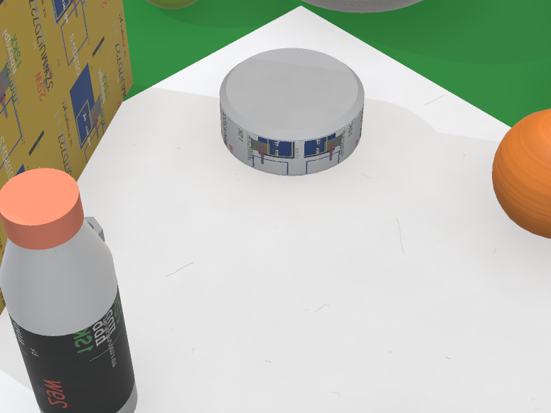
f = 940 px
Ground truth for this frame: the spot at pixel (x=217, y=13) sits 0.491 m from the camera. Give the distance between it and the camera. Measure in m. 0.491 m.
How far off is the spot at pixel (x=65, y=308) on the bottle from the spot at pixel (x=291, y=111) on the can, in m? 0.162 m.
